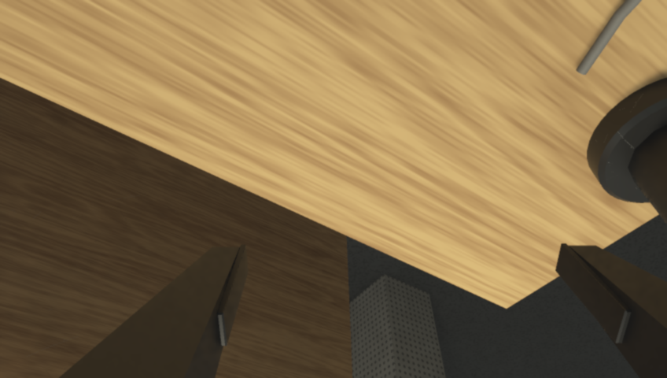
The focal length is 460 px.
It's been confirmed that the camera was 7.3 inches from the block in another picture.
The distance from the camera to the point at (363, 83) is 10.7 inches.
